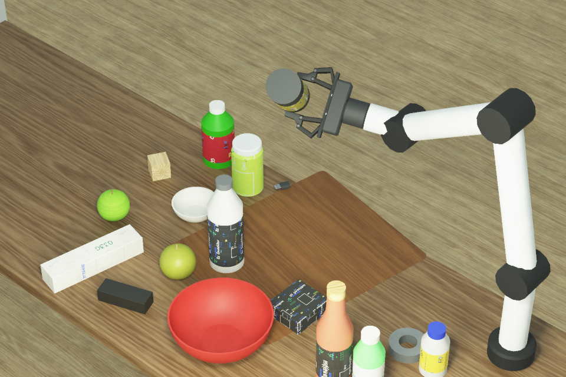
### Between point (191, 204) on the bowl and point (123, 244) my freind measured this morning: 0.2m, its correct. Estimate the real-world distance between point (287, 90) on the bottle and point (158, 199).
0.51m

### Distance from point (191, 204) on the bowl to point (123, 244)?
0.2m

